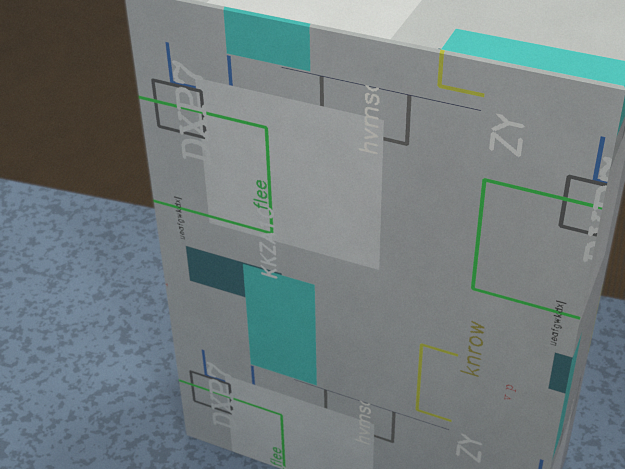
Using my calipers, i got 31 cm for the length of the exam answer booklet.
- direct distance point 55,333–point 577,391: 26.2 cm
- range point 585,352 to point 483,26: 15.3 cm
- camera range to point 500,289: 34.7 cm
